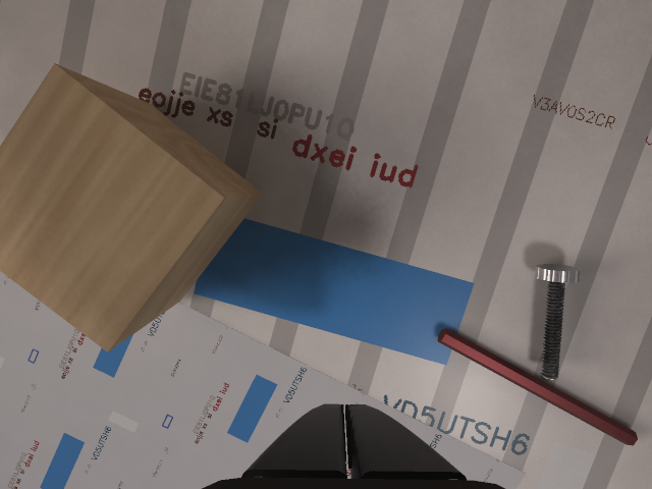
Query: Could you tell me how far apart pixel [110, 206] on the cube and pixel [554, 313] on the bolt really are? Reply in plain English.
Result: About 14.8 cm.
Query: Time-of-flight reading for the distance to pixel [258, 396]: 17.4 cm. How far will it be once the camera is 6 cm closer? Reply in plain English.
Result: That would be 11.4 cm.
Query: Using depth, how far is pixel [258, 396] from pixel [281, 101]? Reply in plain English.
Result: It comes to 11.4 cm.
